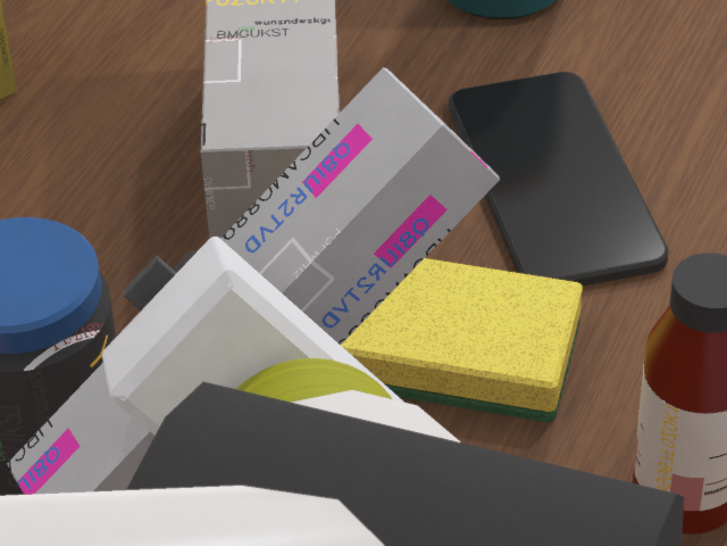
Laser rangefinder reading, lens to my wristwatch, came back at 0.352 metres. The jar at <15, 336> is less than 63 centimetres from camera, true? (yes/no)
no

